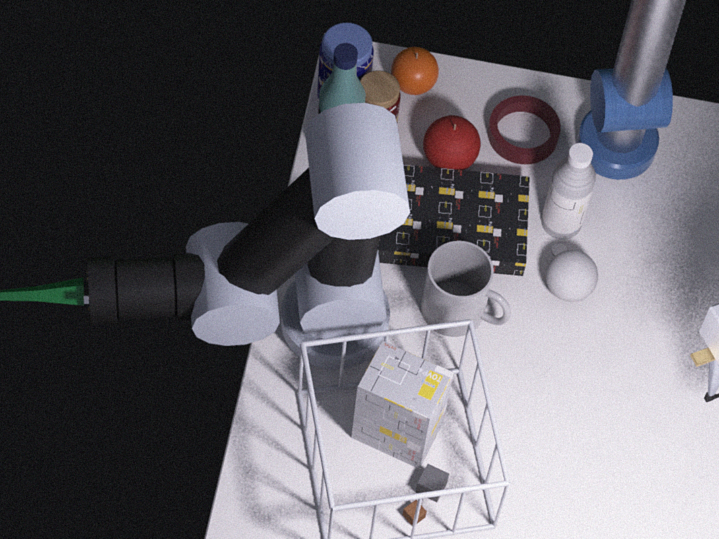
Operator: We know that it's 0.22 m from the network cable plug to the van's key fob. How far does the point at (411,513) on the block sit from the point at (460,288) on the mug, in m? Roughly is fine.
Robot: 0.3 m
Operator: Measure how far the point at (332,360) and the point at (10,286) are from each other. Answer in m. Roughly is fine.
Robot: 1.1 m
